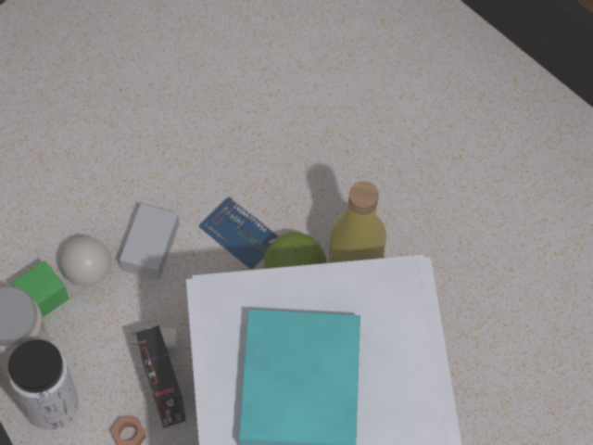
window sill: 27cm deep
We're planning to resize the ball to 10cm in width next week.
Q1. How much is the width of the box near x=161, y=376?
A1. 3cm

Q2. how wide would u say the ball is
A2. 5cm

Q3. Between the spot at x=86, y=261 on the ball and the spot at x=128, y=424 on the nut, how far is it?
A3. 19cm

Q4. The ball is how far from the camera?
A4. 158cm

